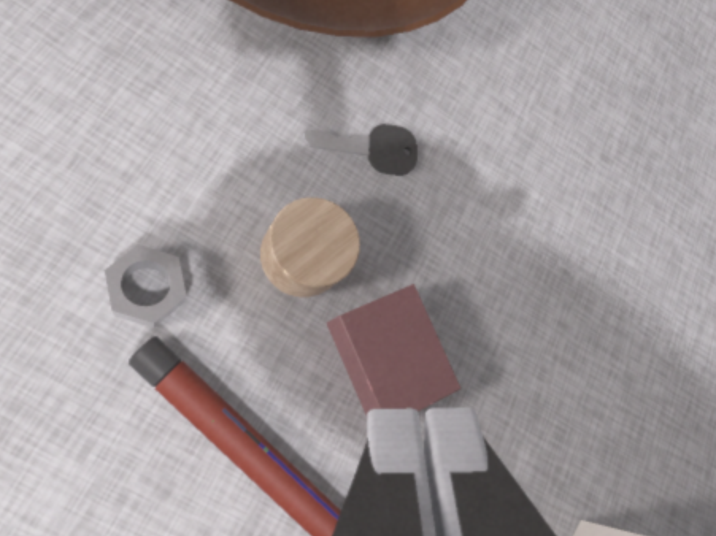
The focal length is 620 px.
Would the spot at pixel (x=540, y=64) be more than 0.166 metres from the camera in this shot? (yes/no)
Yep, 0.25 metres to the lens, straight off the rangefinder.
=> yes
